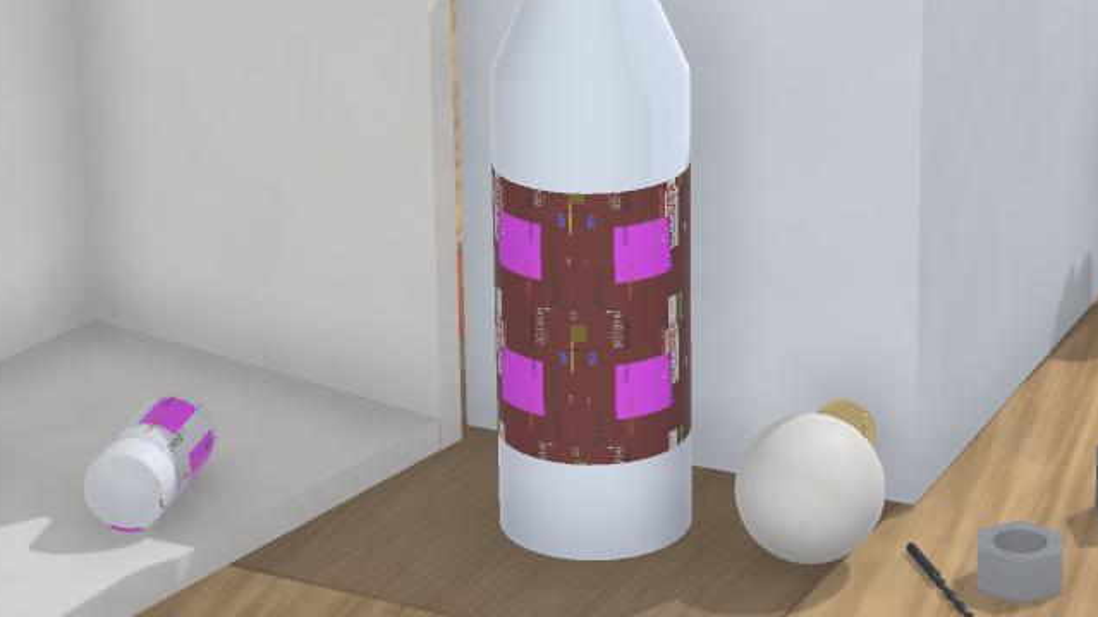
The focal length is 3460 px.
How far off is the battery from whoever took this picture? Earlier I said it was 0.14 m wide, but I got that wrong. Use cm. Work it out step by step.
True size ≈ 3.2 cm
Edge pixels: (120, 435), (182, 489)
Size in the image = sqrt((182 - 120)^2 + (489 - 435)^2) = 82 px
Distance from the camera = focal length * true size / size in the image = 3460 * 3.2 / 82 = 135.0 cm
